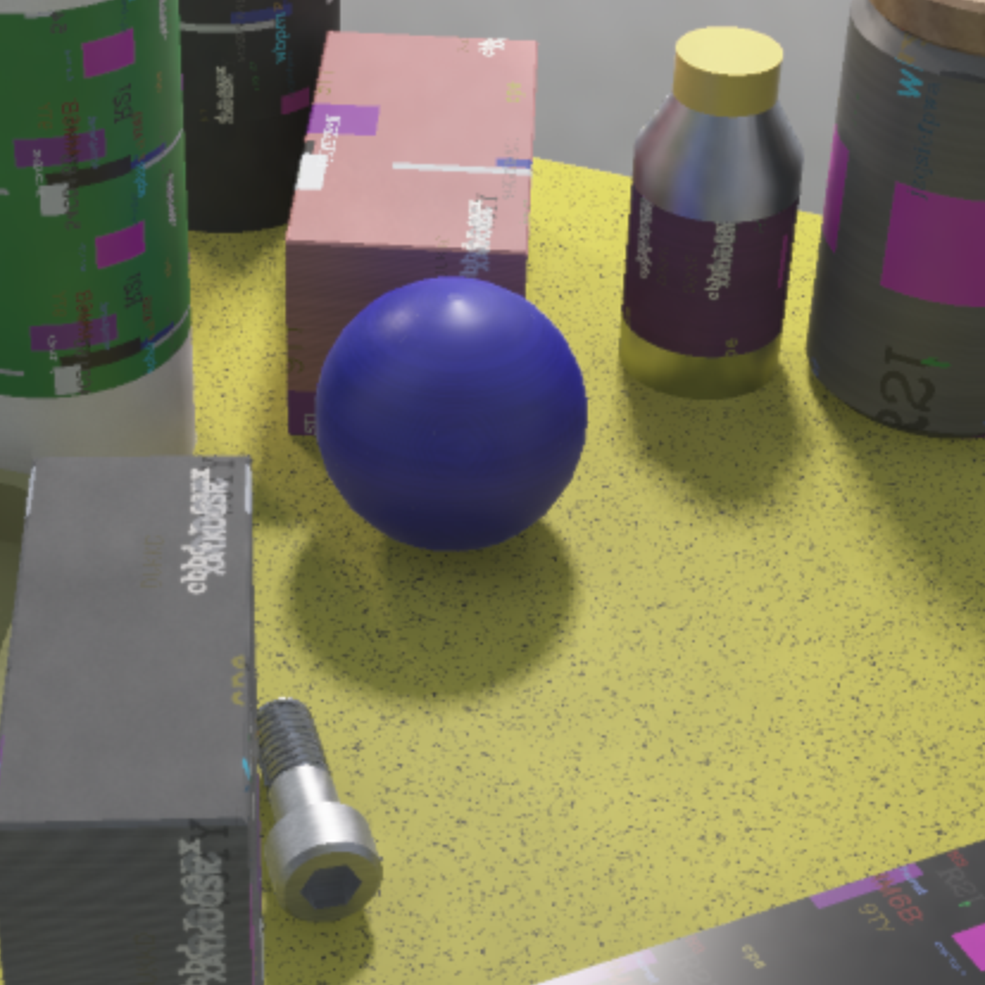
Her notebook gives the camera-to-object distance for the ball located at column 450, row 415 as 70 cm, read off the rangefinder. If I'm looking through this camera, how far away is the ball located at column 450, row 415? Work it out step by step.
Depth ≈ 70.0 cm (your figure)
No estimate is needed, so the answer is 70.0 cm.
